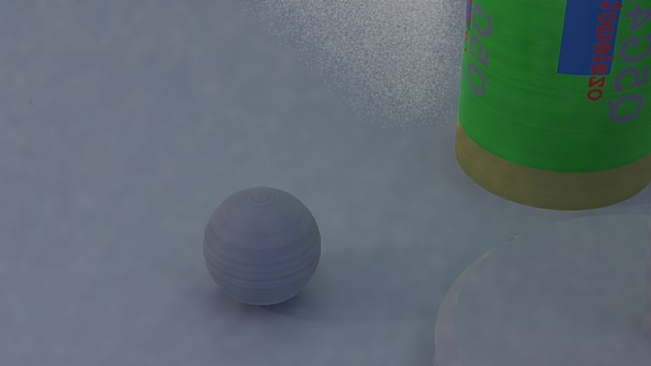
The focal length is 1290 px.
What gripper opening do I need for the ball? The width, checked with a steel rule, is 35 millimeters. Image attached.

35 millimeters

